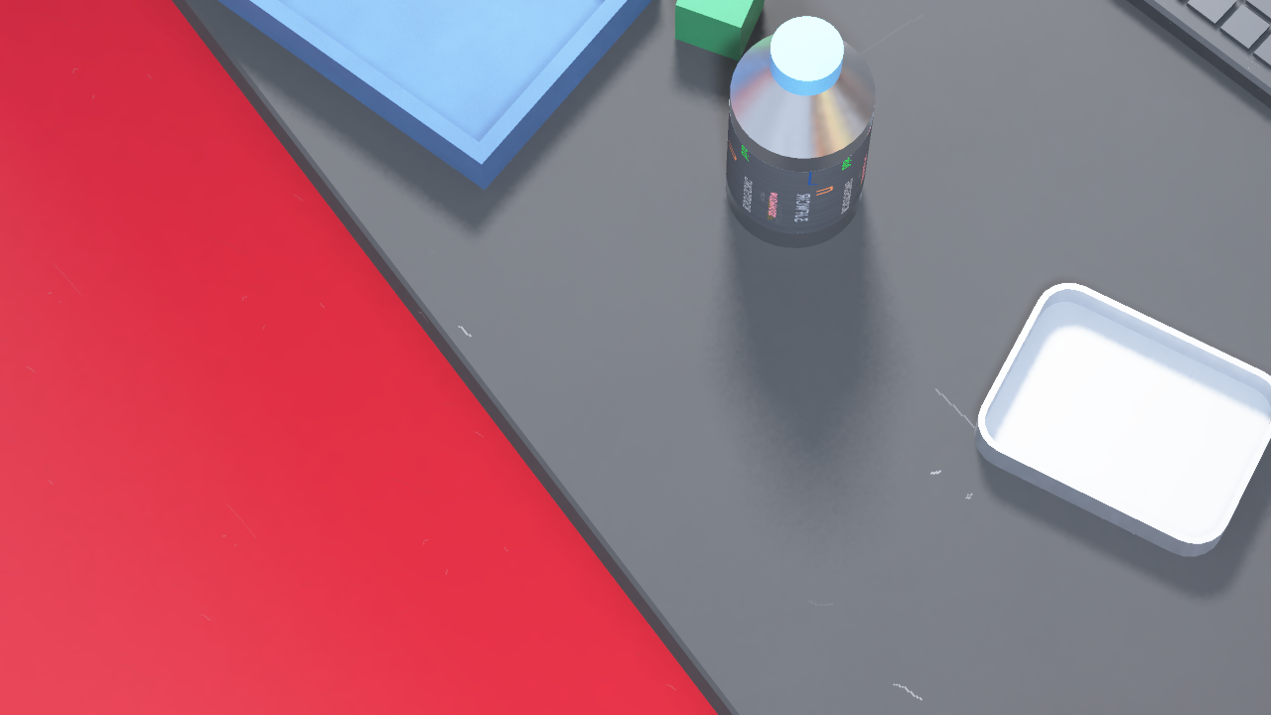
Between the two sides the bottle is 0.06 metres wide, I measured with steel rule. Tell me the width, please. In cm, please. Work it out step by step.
True span: about 6.0 cm (given)
There's nothing to calculate: the width is 6.0 cm.
